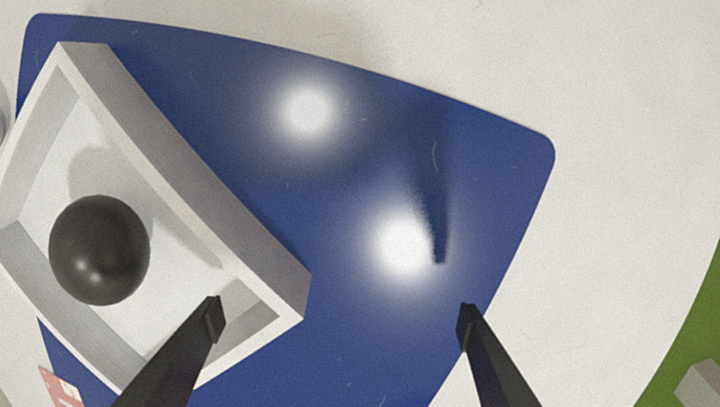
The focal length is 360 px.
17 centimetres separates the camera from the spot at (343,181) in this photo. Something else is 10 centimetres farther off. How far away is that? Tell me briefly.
That comes to 27 centimetres.
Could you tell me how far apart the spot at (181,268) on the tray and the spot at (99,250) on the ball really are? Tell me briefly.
5.9 centimetres
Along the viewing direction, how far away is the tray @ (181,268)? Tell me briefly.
18.2 centimetres from the camera.
